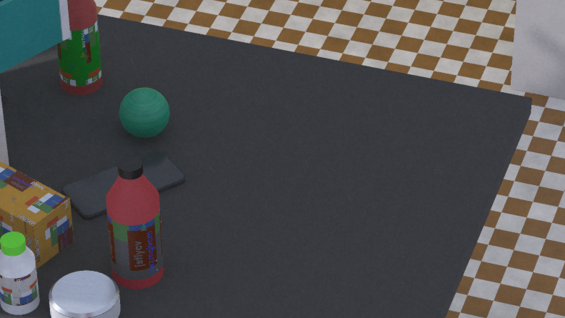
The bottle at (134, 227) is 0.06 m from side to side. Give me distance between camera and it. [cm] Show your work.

Actual span ≈ 6.0 cm, as given
Edges: (108, 224), (160, 220)
Apparent span = √((160 - 108)² + (224 - 220)²) = 52 px
Focal length ≈ 2200 px
Depth = focal length · actual span / apparent span = 2200 · 6.0 / 52 = 253.8 cm
